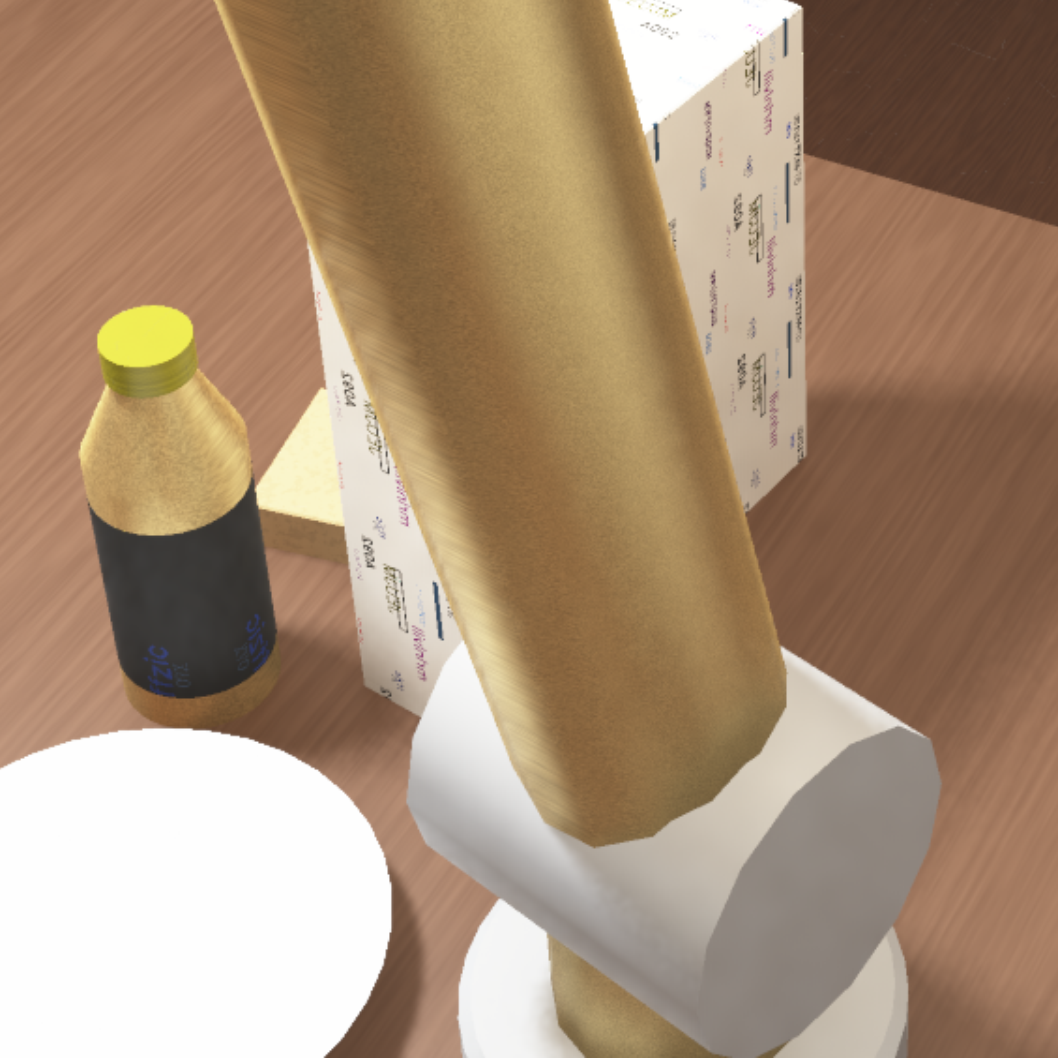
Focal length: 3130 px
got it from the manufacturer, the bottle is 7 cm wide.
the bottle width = 7 cm
